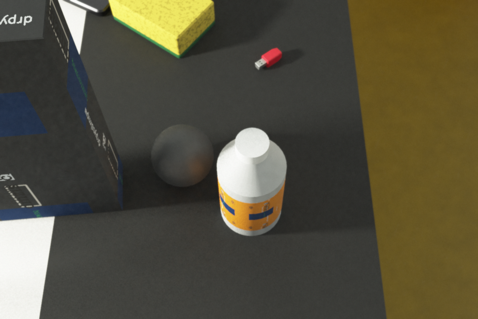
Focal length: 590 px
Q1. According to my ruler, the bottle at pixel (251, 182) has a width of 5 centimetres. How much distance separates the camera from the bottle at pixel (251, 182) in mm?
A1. 429 millimeters

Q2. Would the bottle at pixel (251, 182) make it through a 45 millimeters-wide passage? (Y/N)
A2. N

